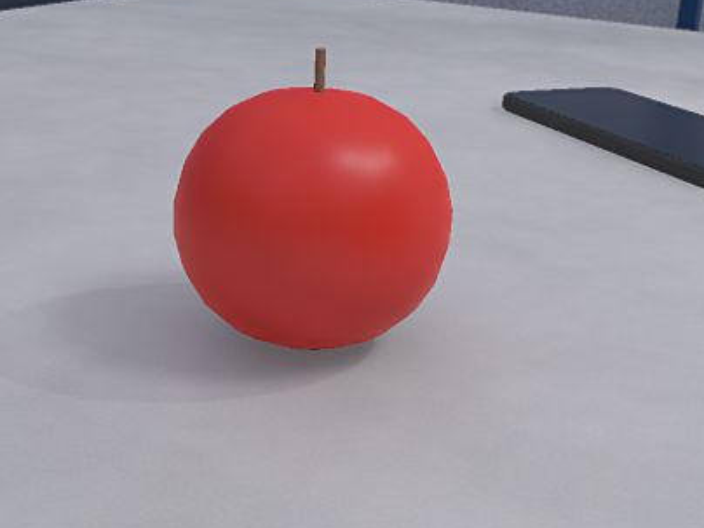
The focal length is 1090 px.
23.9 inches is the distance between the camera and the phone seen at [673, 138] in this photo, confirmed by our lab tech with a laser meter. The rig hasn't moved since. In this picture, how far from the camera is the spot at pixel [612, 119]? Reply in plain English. It's 25.4 inches away.
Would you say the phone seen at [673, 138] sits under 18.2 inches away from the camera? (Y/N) N
